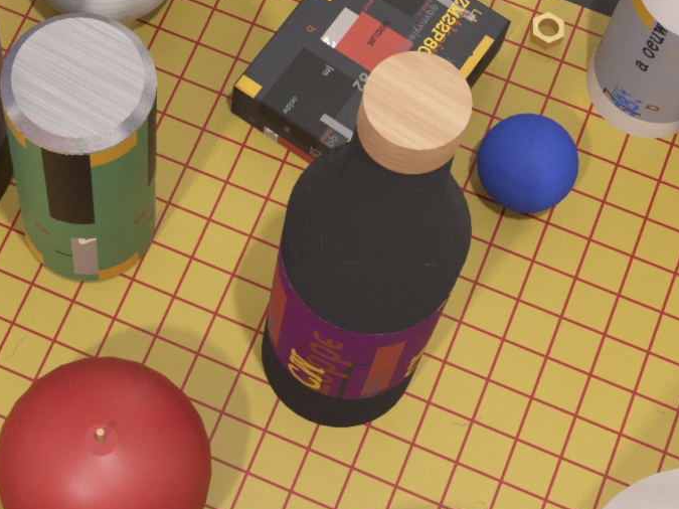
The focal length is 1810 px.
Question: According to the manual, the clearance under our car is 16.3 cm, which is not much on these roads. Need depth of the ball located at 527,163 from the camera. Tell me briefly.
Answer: Somewhere near 70.2 cm.

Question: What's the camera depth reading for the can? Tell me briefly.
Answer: 60.2 cm from the camera.

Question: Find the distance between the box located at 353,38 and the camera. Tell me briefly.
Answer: Approximately 73.6 cm.

